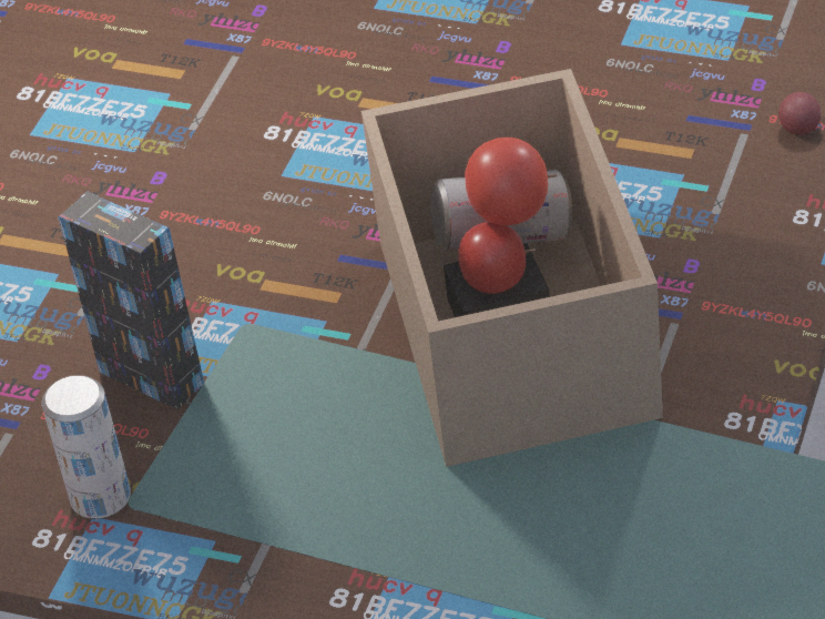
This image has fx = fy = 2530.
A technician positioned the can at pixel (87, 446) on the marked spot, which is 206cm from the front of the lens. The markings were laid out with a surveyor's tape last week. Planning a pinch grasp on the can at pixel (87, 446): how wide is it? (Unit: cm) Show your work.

Depth: about 206.0 cm (your figure)
Opposite edges: (57, 455), (117, 438)
Apparent size = sqrt((117 - 57)^2 + (455 - 438)^2) = 62 px
Actual size = depth * apparent size / focal length = 206.0 * 62 / 2530 = 5.0 cm
